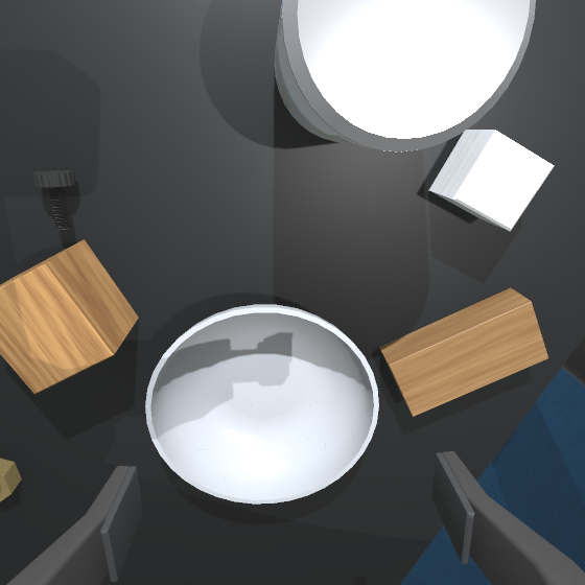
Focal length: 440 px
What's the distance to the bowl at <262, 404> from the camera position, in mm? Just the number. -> 291
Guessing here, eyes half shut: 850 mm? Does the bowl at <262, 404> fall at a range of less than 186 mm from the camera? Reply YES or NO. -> NO
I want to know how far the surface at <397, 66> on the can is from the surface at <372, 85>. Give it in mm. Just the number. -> 9
